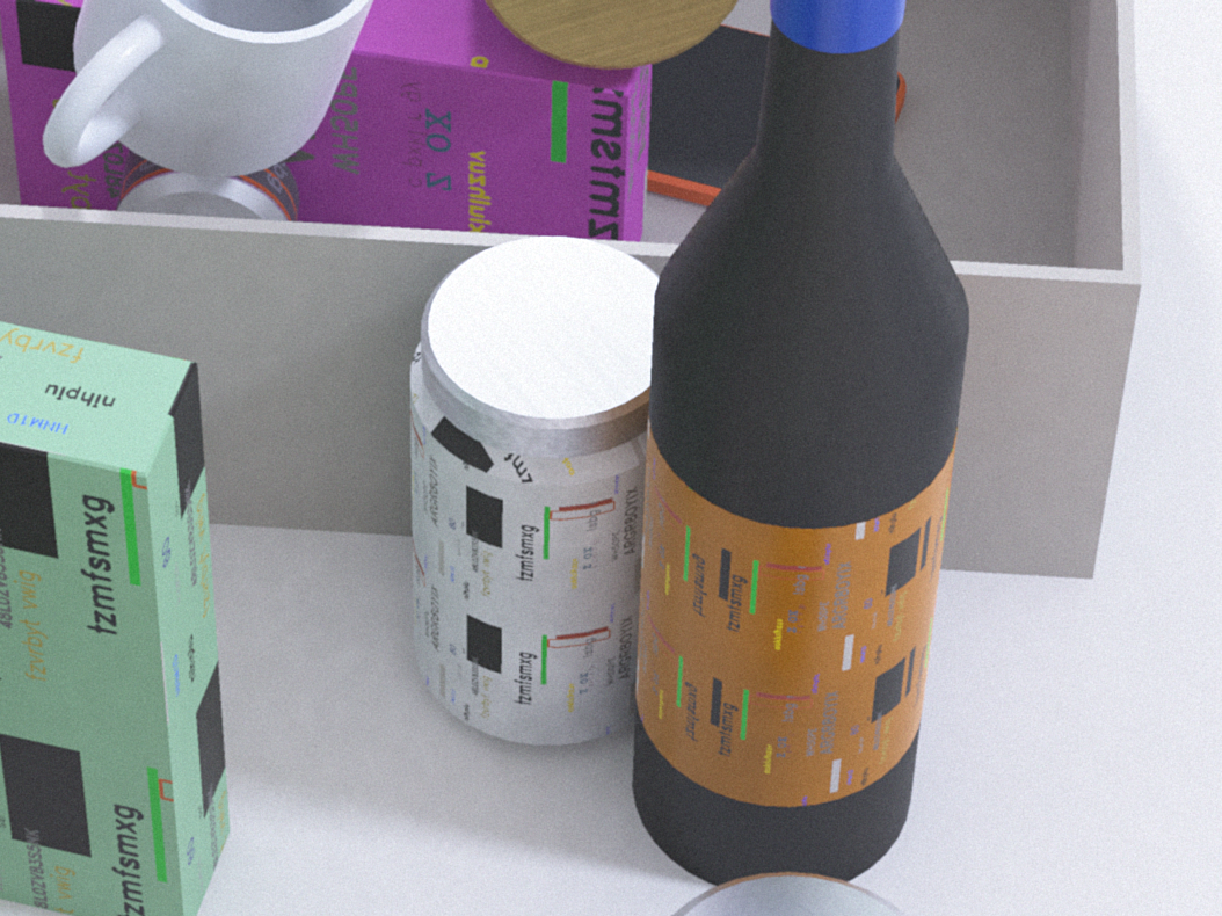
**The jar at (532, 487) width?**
2.5 inches.

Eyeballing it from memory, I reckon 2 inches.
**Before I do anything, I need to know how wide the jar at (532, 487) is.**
2.5 inches.

